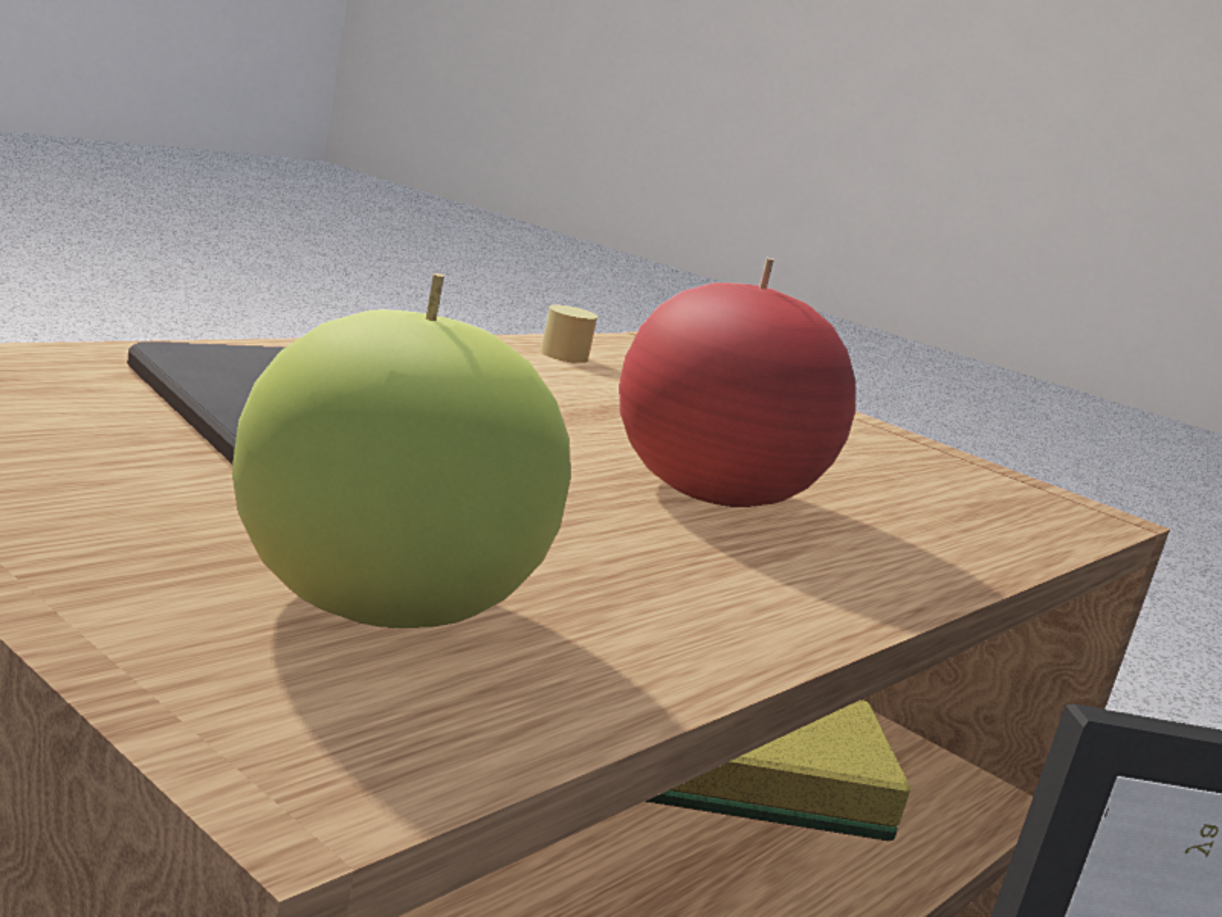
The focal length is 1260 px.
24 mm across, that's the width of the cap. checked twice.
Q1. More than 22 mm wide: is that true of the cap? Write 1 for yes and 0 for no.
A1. 1

